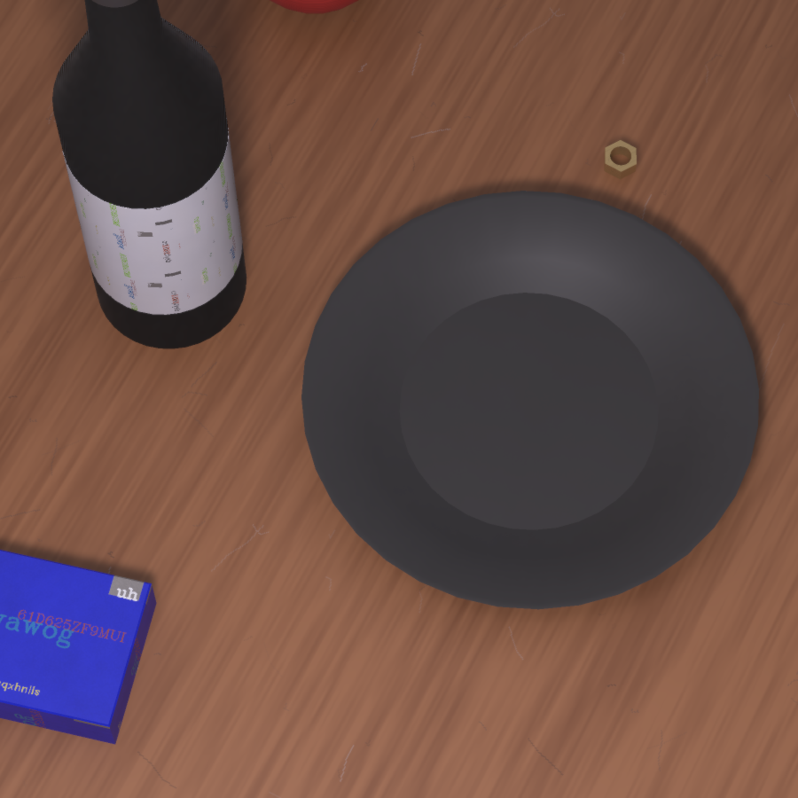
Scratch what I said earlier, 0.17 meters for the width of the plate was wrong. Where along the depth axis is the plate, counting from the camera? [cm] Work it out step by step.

Real span ≈ 22.2 cm
Endpoints: (303, 385), (758, 414)
Span in pixels = √((758 − 303)² + (414 − 385)²) = 456 px
Focal length ≈ 2820 px
Distance from the camera = focal length × real span ÷ span in pixels = 2820 × 22.2 ÷ 456 = 137.3 cm
